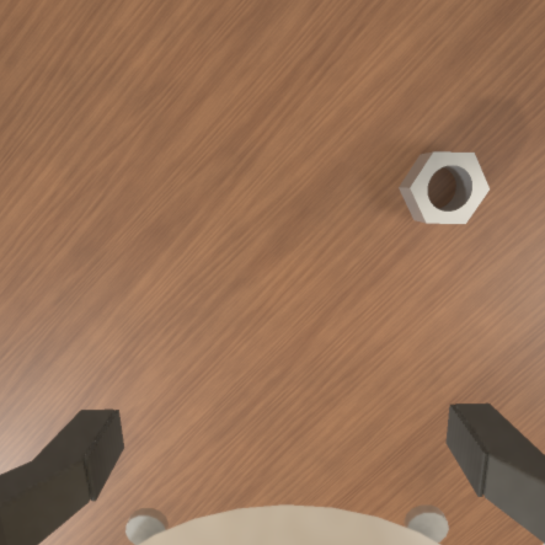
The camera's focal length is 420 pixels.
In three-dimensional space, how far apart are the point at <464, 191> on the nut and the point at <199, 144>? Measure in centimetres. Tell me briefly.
12.9 centimetres

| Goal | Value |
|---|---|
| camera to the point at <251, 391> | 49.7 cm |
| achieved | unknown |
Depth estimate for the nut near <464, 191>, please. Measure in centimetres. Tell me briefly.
It's about 20.1 centimetres away.

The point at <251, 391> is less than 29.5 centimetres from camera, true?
Yes.

